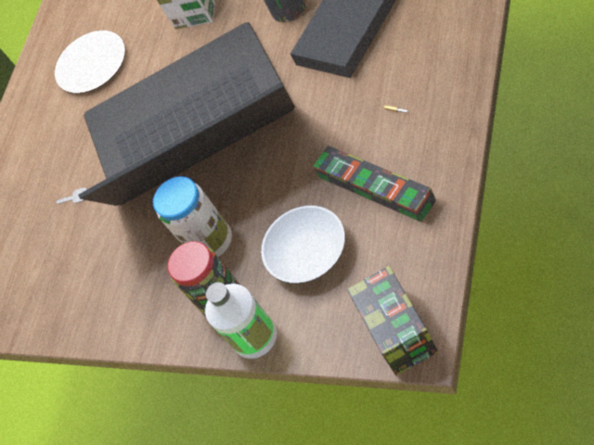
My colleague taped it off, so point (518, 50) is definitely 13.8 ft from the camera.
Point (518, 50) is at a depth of 13.8 ft.
